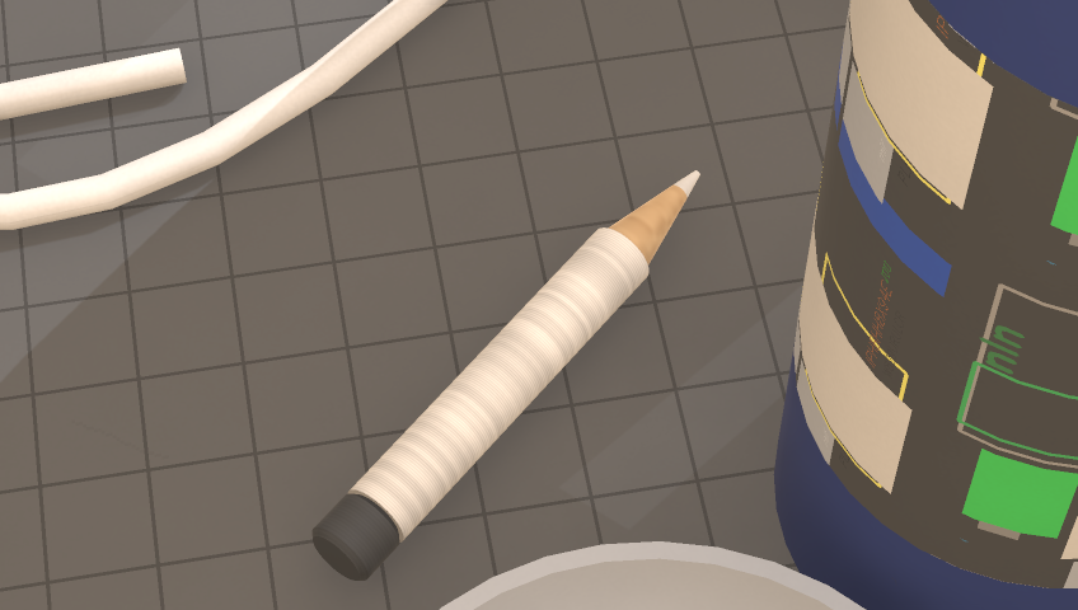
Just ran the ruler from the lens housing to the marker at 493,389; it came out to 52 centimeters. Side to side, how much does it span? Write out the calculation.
Depth: about 52.0 cm (from the question)
Edges: (489, 345), (539, 392)
Apparent span = sqrt((539 - 489)^2 + (392 - 345)^2) = 69 px
Focal length: about 2490 px
Real span = depth * apparent span / focal length = 52.0 * 69 / 2490 = 1.4 cm
